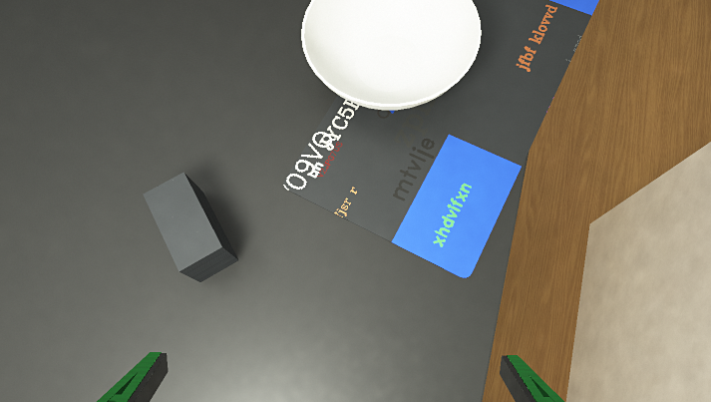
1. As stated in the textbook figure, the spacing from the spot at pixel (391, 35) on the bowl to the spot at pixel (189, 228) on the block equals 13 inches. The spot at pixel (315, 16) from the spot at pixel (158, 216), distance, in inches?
10.9 inches
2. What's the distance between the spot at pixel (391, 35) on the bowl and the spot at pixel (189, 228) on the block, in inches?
The answer is 13 inches.
